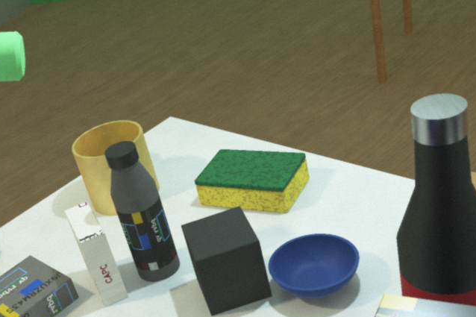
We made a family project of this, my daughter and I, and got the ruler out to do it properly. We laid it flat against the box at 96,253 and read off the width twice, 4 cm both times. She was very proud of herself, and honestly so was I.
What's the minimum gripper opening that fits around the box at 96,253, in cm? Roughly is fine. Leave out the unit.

4

